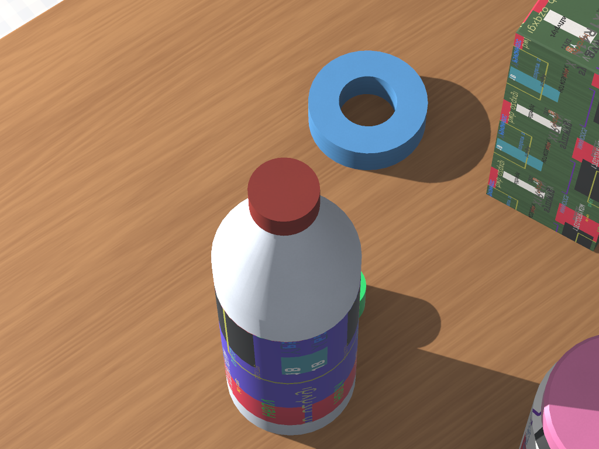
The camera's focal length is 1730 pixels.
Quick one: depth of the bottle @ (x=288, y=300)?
Approximately 0.745 meters

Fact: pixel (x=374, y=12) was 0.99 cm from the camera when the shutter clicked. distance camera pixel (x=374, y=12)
That 0.99 cm doesn't fit this picture. I'd estimate 0.995 meters.

